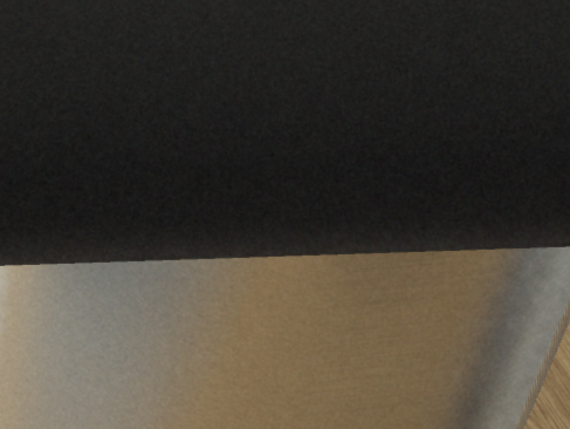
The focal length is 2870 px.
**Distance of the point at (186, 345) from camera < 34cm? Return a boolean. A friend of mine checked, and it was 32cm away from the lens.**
true

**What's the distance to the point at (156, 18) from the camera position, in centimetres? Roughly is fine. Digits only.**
25

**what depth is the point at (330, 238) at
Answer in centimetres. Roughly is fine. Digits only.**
28

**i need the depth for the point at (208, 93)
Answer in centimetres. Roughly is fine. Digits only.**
25

